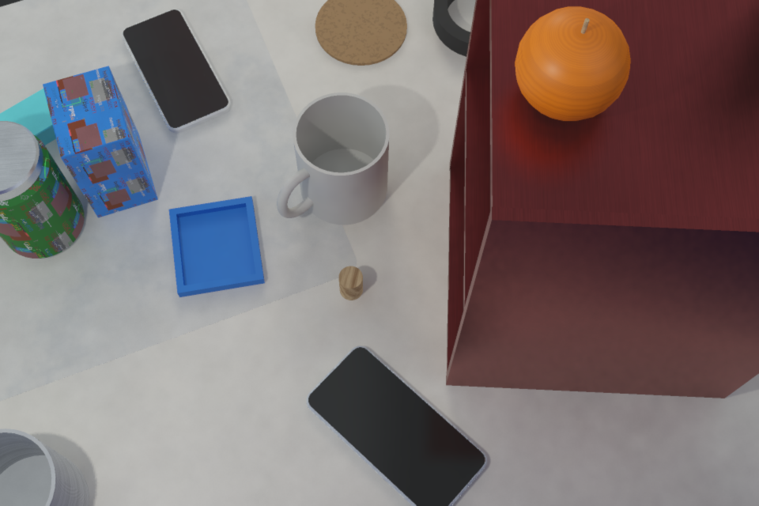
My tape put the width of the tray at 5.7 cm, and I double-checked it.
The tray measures 5.7 cm across.
